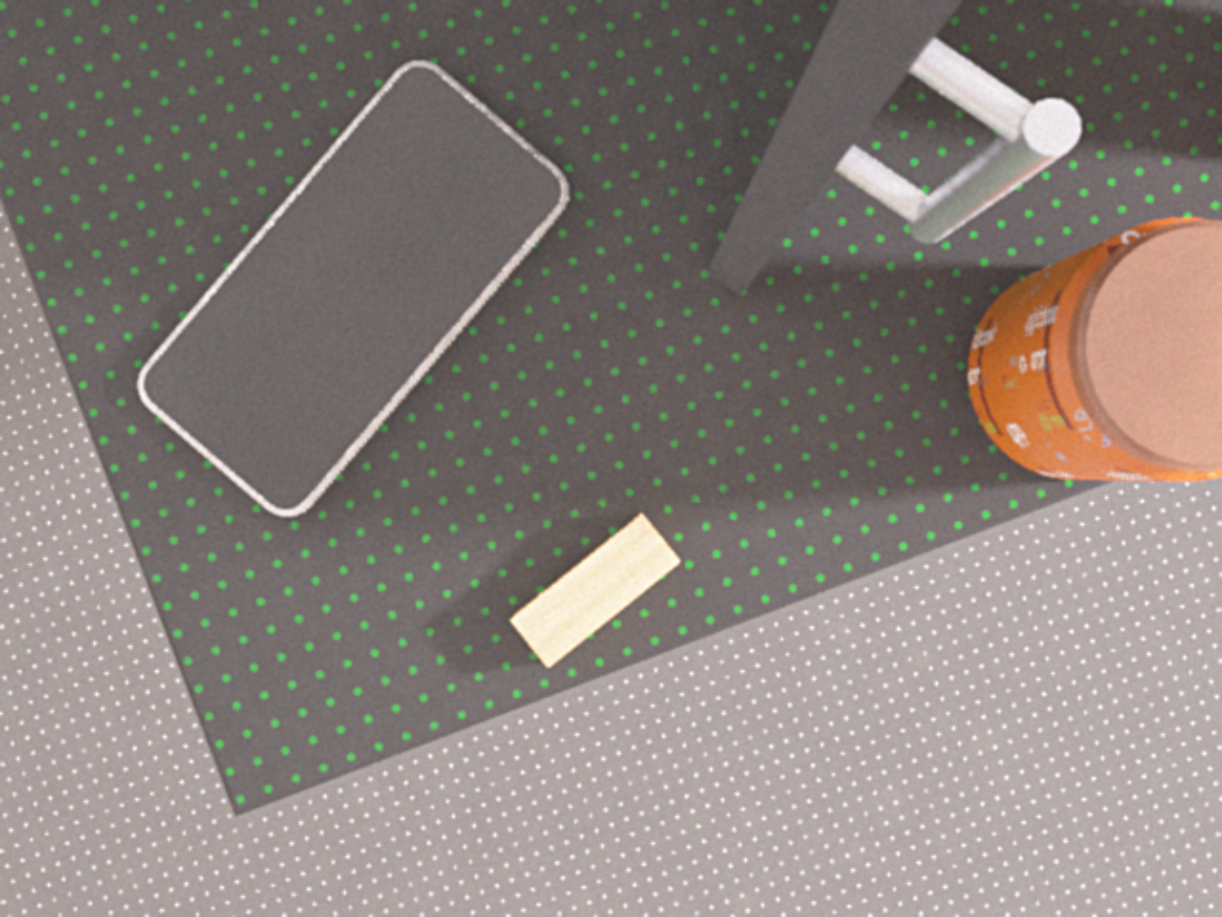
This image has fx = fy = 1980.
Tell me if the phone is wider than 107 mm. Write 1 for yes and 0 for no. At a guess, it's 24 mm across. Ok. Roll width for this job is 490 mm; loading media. 0
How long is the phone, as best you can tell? Approx. 150 mm
